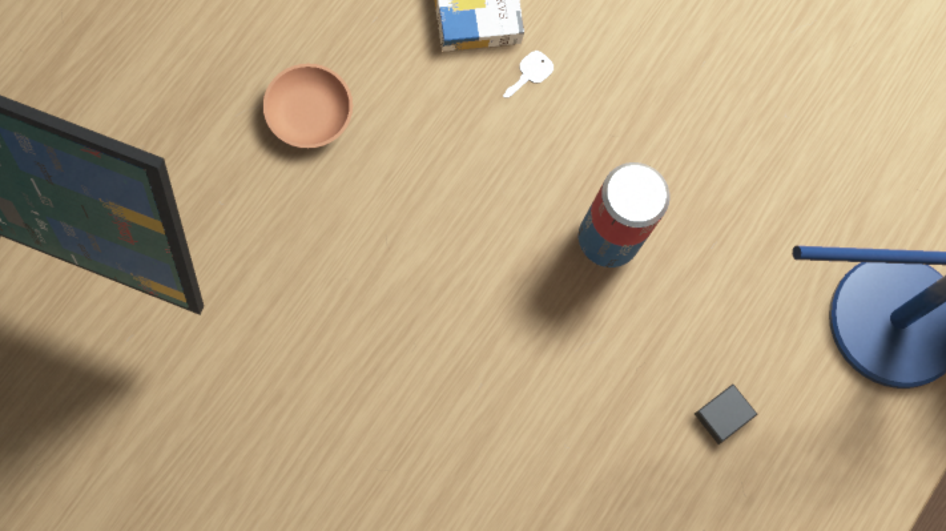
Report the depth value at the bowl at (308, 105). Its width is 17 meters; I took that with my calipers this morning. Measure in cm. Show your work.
17 meters can't be right, so I'll go by the picture.
True size ≈ 7.6 cm
Endpoints: (264, 105), (351, 105)
Apparent size = 351 − 264 = 87 px
Focal length ≈ 1690 px
Depth = focal length × true size ÷ apparent size = 1690 × 7.6 ÷ 87 = 147.6 cm
